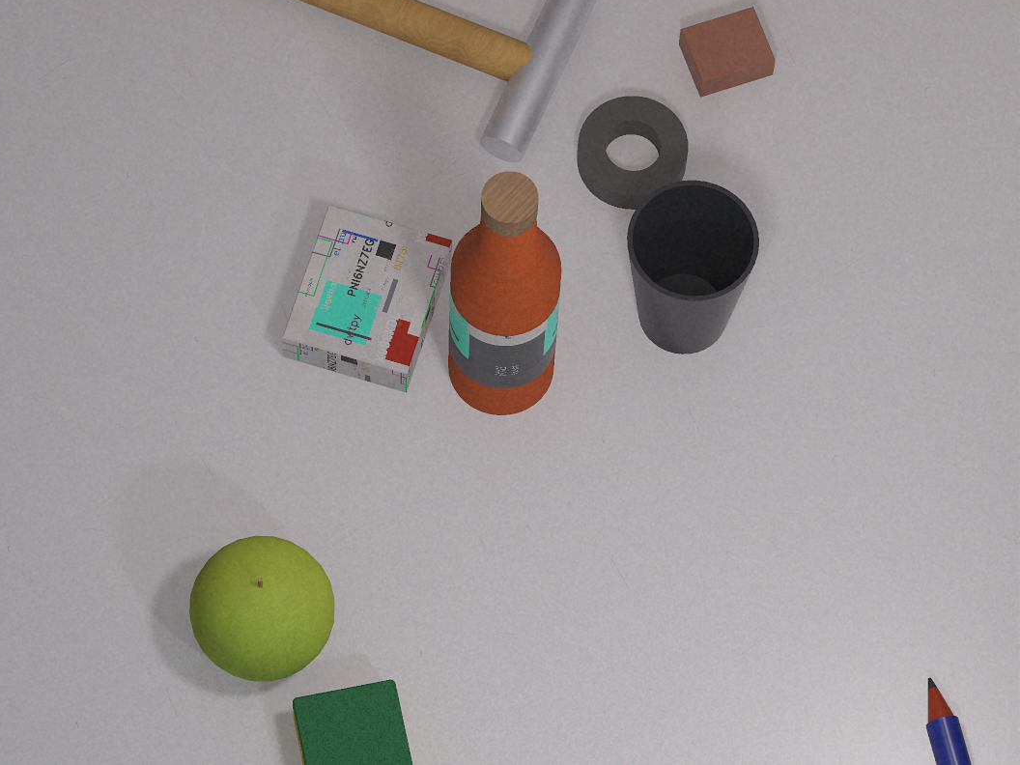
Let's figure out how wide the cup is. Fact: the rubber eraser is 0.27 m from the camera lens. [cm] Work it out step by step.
Distance from the camera ≈ 269.1 cm
Opposite edges: (627, 238), (742, 291)
Size in the image = √((742 − 627)² + (291 − 238)²) = 127 px
Focal length ≈ 4890 px
Real size = distance from the camera × size in the image ÷ focal length = 269.1 × 127 ÷ 4890 = 7.0 cm
